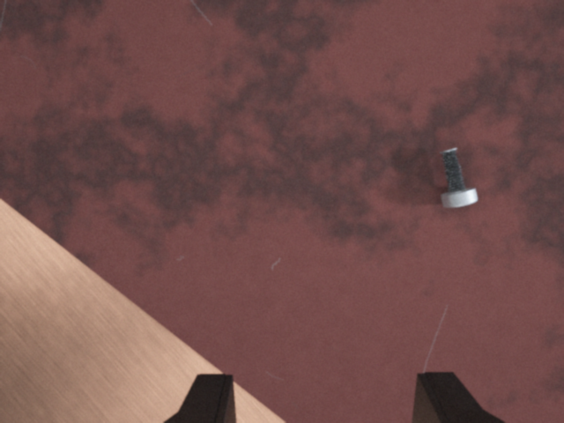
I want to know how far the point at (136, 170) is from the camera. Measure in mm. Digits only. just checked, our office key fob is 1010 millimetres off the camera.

193

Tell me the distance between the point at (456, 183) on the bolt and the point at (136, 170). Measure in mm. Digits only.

163

